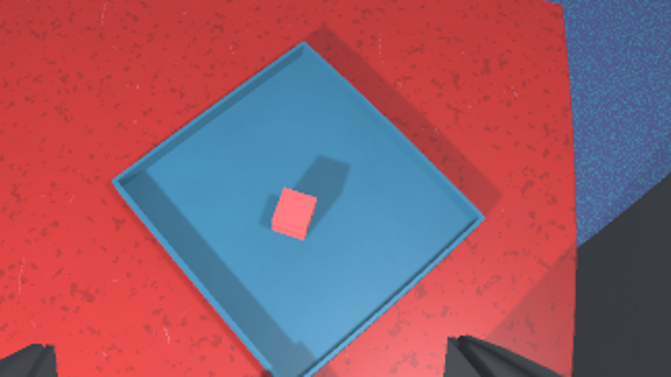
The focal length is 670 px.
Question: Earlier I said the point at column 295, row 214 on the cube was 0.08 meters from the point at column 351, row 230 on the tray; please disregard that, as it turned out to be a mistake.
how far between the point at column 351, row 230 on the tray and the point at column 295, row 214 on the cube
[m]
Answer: 0.049

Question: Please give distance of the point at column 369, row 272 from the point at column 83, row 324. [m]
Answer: 0.208

